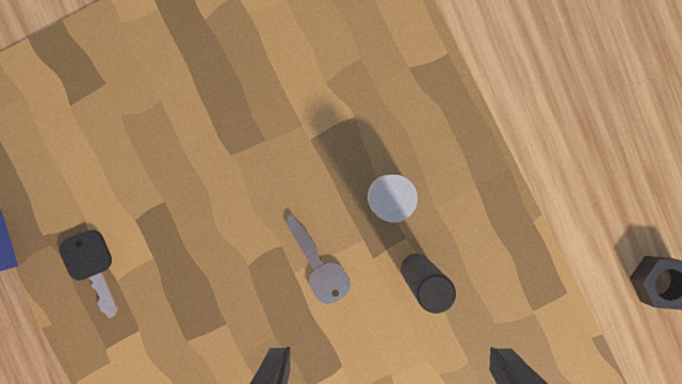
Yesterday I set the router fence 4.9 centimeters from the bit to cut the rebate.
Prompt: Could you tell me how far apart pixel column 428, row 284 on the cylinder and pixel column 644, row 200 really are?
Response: Close to 14.8 centimeters.

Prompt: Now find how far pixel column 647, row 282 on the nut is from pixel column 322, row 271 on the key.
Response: Estimated: 17.1 centimeters.

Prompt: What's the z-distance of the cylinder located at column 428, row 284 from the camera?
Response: 23 centimeters from the camera.

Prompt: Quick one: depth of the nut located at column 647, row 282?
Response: The nut located at column 647, row 282 sits about 28.2 centimeters away.

